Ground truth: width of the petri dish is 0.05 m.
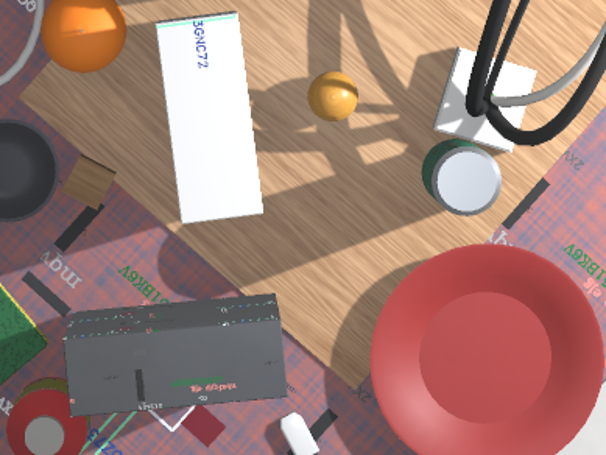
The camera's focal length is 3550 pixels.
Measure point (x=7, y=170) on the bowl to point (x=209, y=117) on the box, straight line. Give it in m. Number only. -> 0.27
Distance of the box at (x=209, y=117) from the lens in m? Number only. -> 2.6
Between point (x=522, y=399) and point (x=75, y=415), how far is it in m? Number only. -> 0.41
